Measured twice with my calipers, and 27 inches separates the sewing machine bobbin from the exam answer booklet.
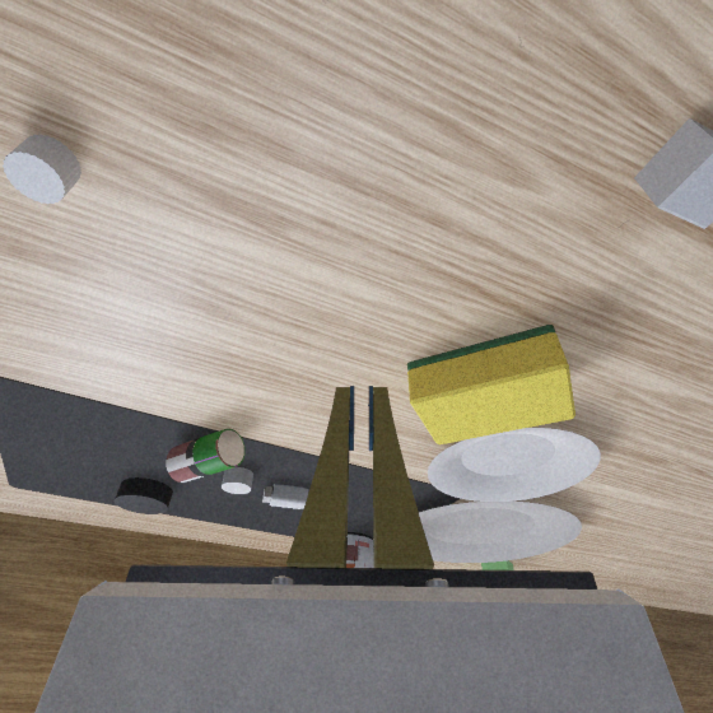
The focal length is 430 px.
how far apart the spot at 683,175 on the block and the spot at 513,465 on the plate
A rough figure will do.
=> about 12 inches
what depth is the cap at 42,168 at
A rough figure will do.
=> about 7 inches
